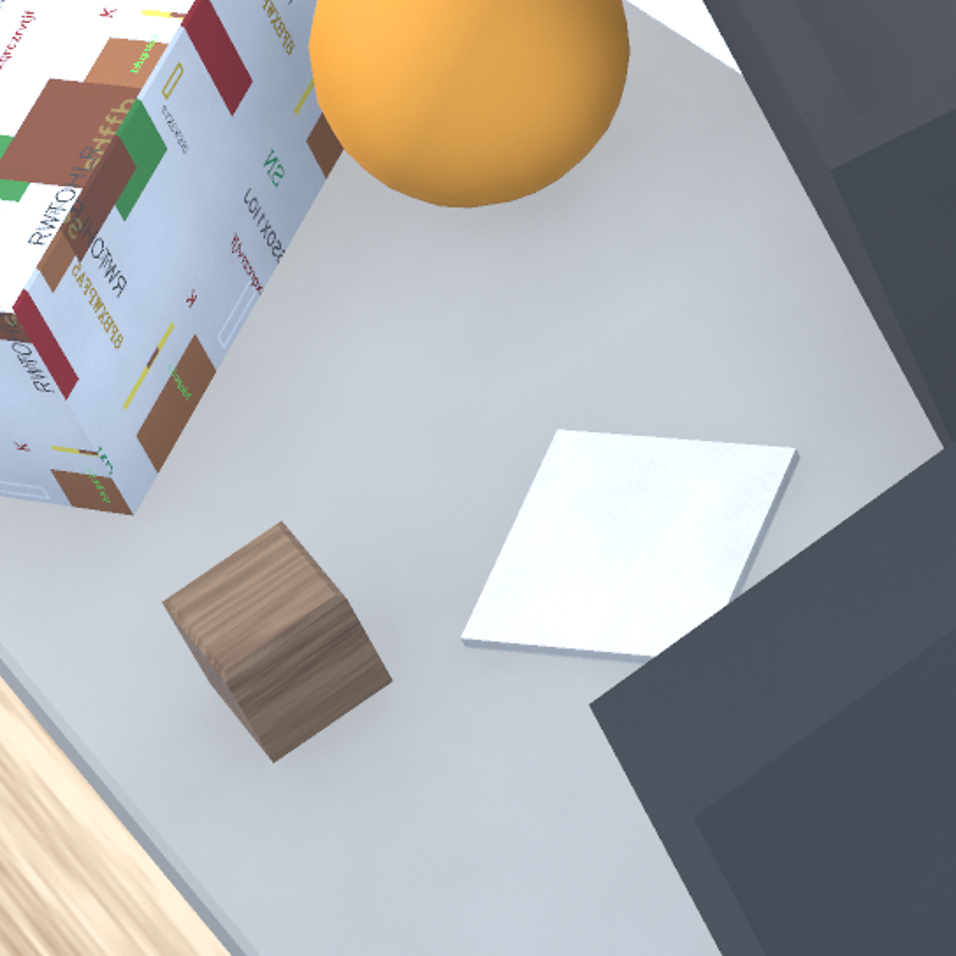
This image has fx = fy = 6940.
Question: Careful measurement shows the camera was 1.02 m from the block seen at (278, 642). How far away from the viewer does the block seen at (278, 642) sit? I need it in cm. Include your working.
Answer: Depth ≈ 102.0 cm (as stated)
So the depth is 102.0 cm.
